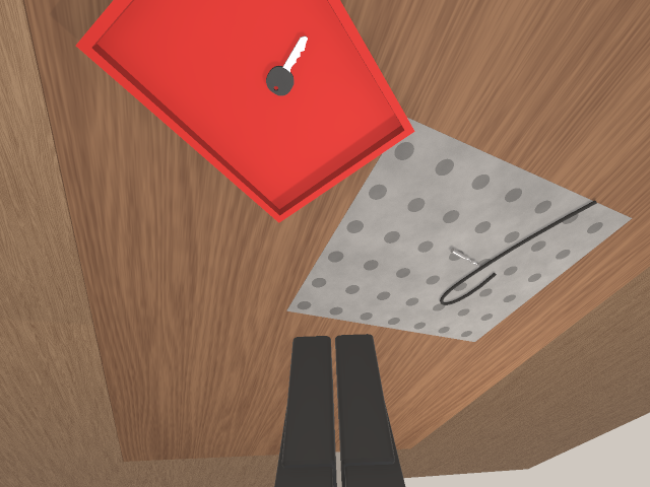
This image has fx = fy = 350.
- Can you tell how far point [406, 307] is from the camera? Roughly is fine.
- 57 cm.
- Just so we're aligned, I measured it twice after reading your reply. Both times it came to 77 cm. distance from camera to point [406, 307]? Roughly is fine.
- 77 cm.
